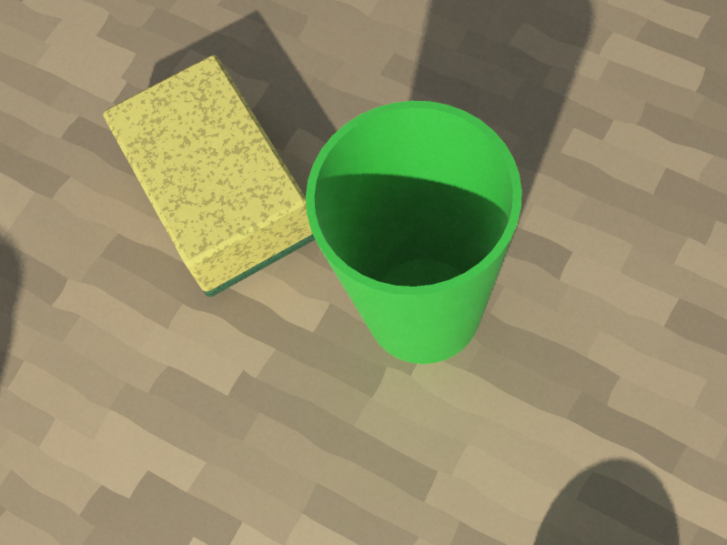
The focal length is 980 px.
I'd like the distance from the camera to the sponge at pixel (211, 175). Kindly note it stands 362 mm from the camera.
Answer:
362 mm, as you mentioned.
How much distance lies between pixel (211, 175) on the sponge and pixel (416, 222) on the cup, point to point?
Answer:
I get 77 mm.
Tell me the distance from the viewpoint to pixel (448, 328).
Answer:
314 mm.
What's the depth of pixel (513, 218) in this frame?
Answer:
276 mm from the camera.
